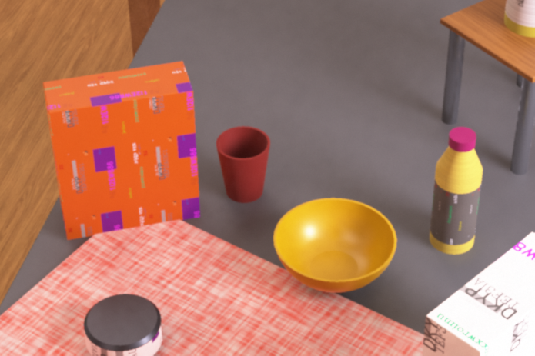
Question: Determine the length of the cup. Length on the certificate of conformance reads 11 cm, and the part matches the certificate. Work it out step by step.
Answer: Physical size = 11.0 cm, as given
There's nothing to calculate: the length is 11.0 cm.
